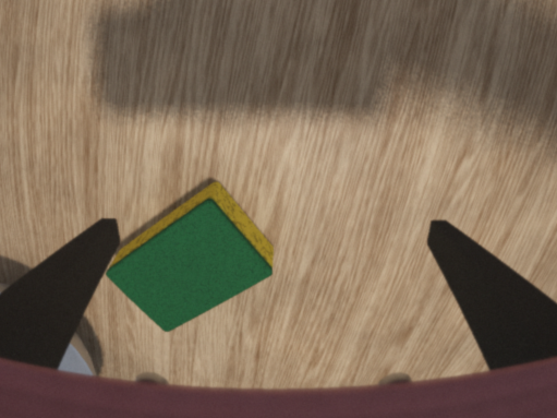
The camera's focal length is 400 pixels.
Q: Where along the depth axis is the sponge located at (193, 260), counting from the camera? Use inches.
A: 10.5 inches
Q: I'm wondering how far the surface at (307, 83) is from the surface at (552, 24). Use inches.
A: 7.3 inches
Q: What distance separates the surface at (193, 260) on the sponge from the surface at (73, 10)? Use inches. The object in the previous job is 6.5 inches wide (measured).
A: 7.5 inches
